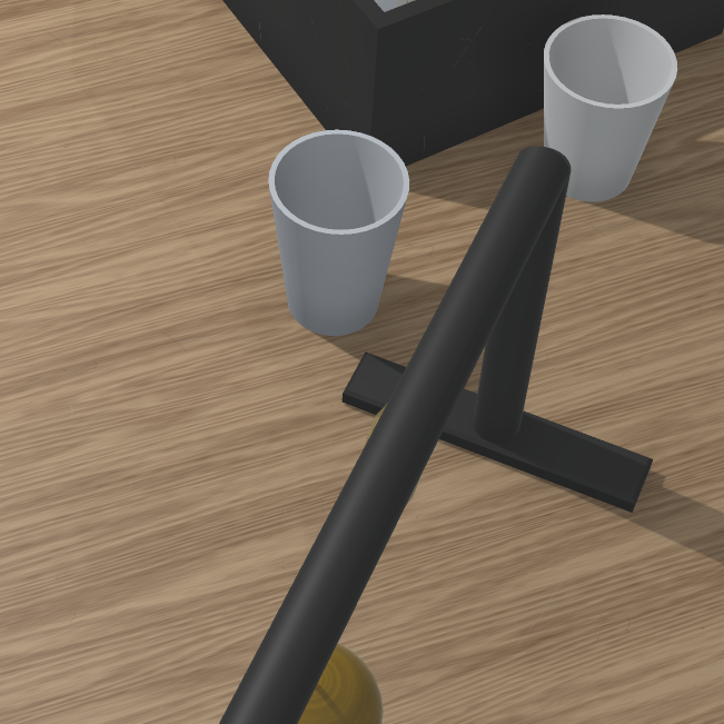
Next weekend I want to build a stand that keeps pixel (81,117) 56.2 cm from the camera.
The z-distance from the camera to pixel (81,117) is 106.9 cm.
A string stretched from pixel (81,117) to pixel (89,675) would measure 36.6 cm.
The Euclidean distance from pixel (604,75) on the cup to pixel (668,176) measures 7.2 cm.
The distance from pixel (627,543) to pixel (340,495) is 28.3 cm.
